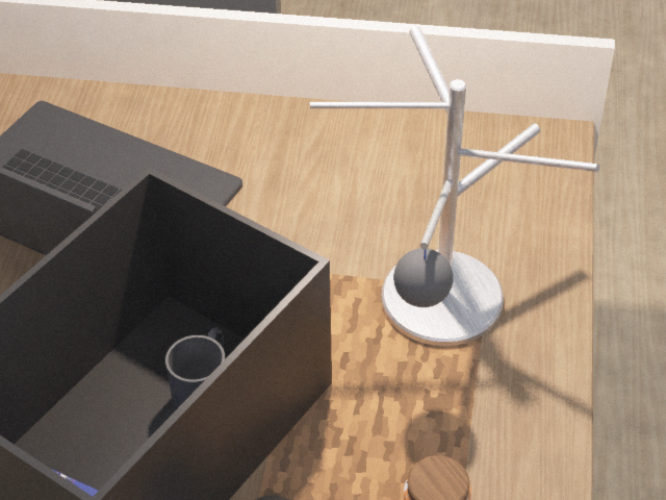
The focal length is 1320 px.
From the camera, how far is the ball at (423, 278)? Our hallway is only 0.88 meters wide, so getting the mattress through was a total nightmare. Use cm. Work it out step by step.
True size ≈ 6.5 cm
Opposite edges: (393, 277), (453, 277)
Size in the image = 453 - 393 = 60 px
Depth = focal length · true size / size in the image = 1320 · 6.5 / 60 = 143.0 cm
